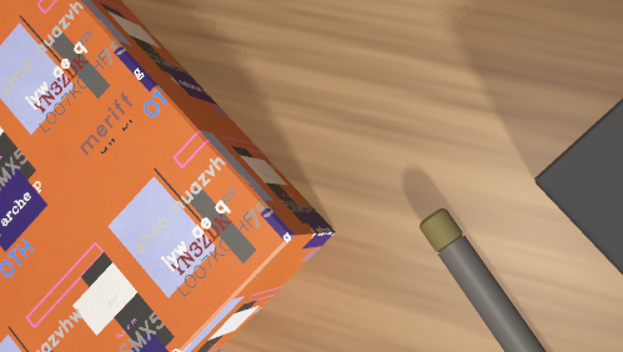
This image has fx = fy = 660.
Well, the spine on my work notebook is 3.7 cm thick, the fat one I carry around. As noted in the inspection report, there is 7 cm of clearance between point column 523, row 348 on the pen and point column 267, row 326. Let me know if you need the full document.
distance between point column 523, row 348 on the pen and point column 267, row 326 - 7 cm
